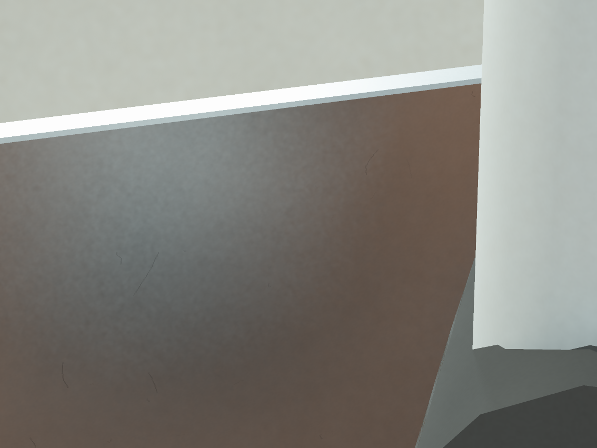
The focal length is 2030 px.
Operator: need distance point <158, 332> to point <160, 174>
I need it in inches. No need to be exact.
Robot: About 2 inches, straight-line.
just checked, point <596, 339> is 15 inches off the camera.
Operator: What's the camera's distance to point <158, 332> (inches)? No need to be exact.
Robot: Depth: 21 inches.
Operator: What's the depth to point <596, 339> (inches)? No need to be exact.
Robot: I'll go with the given 15 inches.
